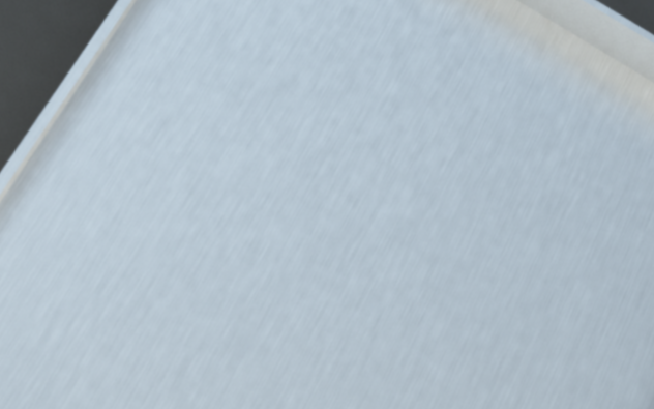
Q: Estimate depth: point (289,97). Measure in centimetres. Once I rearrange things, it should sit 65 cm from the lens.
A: 86.6
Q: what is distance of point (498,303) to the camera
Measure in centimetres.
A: 84.9
